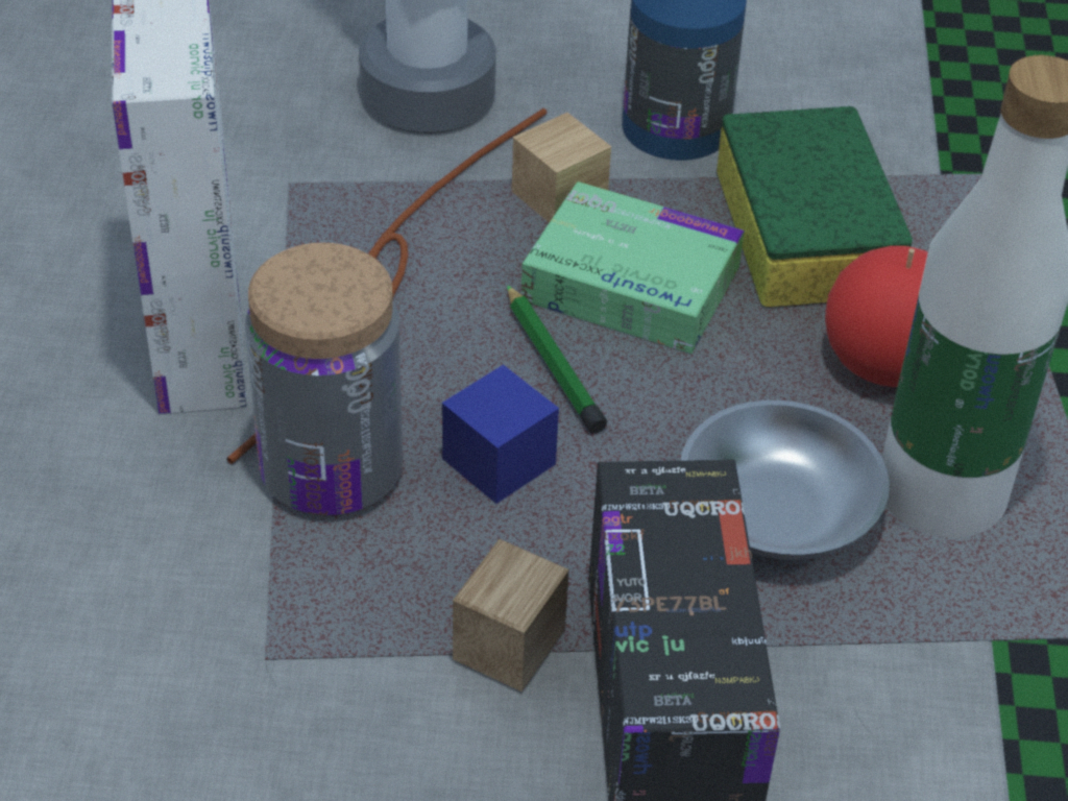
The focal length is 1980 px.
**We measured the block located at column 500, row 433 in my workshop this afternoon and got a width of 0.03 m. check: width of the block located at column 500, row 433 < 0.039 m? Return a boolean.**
True

